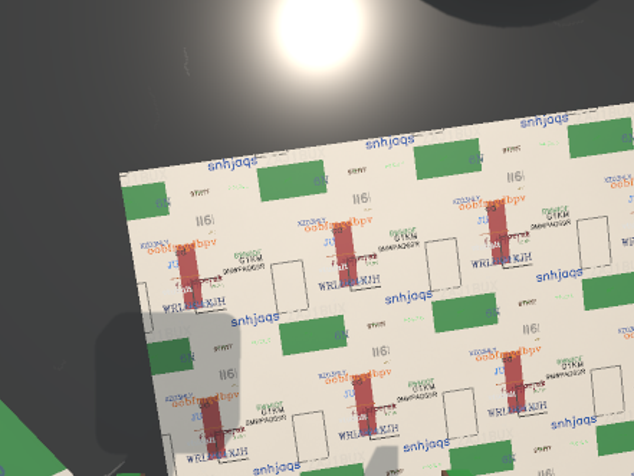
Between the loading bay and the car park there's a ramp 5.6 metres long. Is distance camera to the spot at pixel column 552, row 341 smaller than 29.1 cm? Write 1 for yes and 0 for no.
1

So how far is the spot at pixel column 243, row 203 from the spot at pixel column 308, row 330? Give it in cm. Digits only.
4.6

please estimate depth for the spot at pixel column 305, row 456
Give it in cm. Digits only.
19.9

